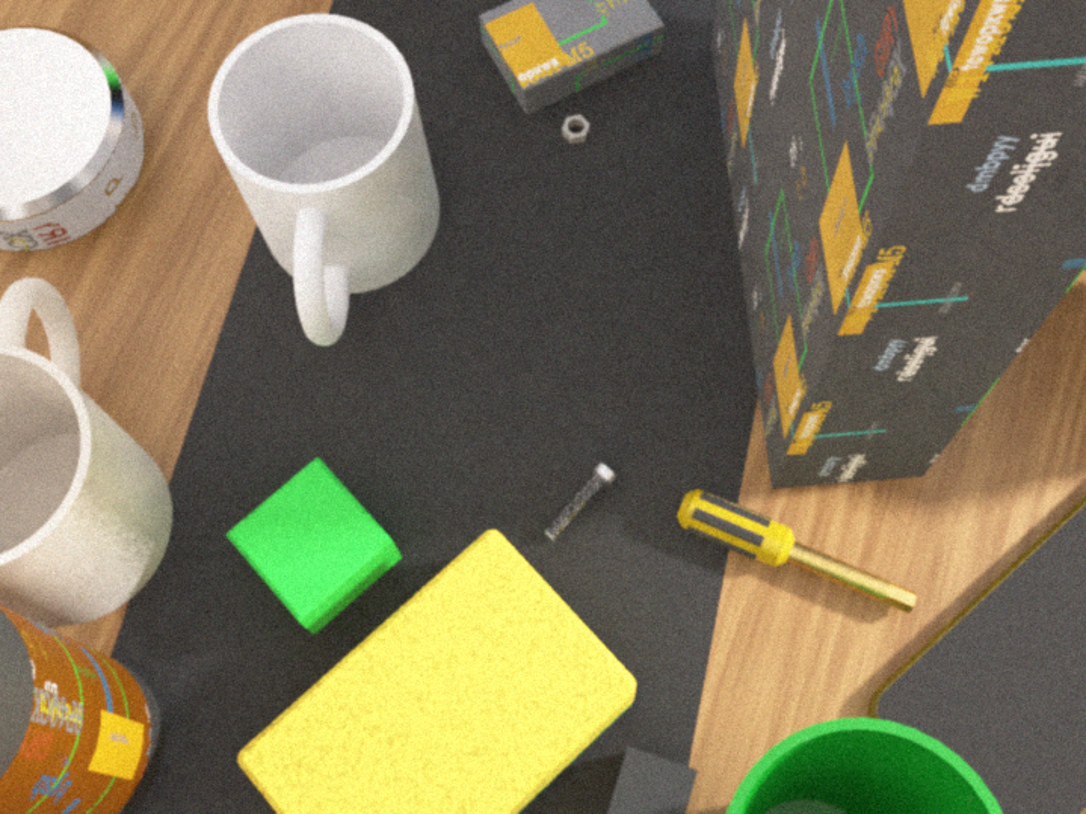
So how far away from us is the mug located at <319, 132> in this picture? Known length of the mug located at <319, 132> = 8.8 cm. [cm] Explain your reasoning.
Actual size ≈ 8.8 cm (as stated)
Edges: (273, 24), (394, 280)
Size in pixels = √((394 − 273)² + (280 − 24)²) = 283 px
Focal length ≈ 1420 px
Distance from the camera = focal length × actual size ÷ size in pixels = 1420 × 8.8 ÷ 283 = 44.2 cm
